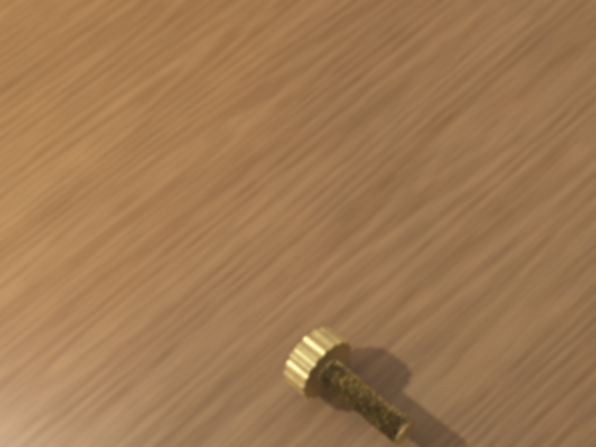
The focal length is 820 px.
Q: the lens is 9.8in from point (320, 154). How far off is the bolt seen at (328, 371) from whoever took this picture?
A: 7.7in.
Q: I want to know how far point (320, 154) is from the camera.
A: 9.8in.
